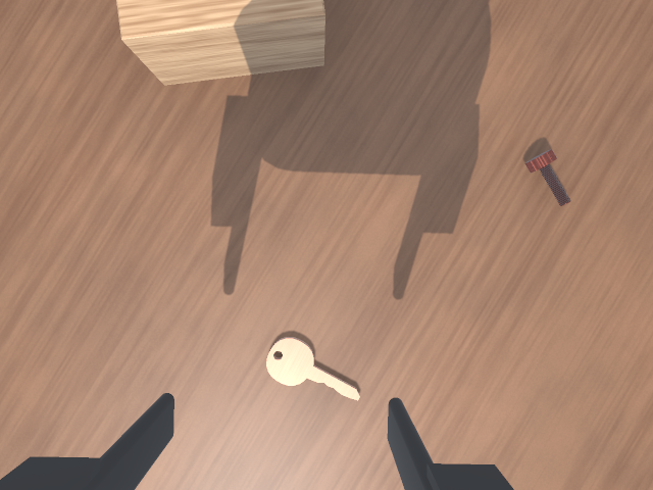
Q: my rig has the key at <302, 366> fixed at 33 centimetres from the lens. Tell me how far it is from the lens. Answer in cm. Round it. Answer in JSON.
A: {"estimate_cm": 33}
